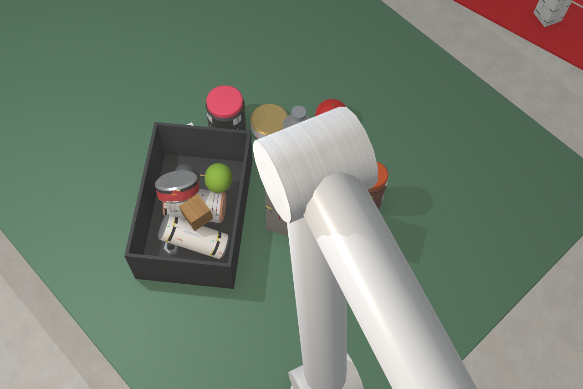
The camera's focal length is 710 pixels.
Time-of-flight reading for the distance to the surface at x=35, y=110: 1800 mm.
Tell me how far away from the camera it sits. 1800 mm
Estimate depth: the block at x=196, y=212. 1522 mm
